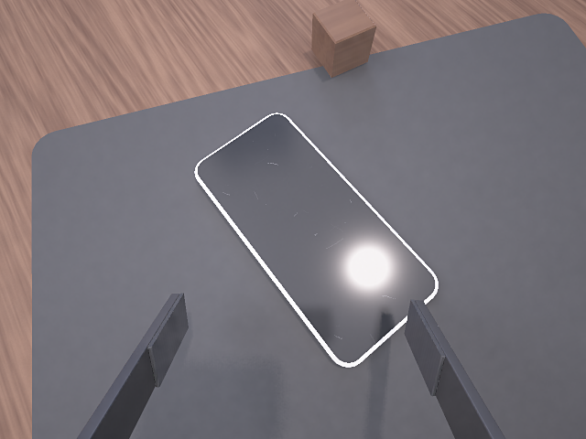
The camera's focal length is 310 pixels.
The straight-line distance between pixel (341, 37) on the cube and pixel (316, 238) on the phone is 12.2 cm.
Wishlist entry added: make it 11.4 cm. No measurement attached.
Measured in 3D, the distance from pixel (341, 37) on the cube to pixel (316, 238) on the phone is 12.2 cm.
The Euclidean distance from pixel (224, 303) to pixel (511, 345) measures 14.8 cm.
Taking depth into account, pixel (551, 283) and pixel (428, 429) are 10 cm apart.
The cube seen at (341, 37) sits 18.5 cm from the camera.
